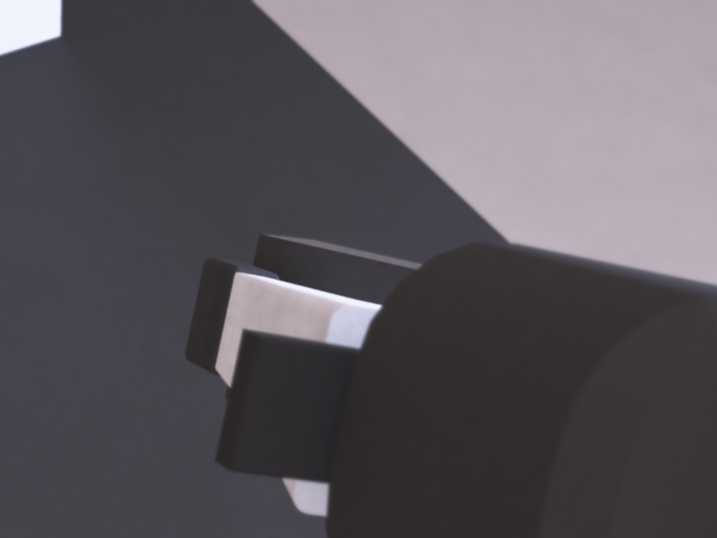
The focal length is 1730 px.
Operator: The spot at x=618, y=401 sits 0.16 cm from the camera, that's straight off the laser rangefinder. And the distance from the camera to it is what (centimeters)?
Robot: 0.16 cm can't be right. It looks like about 15.8 cm.
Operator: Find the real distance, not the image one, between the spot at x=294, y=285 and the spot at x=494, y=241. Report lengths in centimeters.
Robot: Roughly 54.5 cm in a straight line.
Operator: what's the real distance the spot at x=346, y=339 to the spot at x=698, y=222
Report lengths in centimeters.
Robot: Estimated: 196.6 cm.
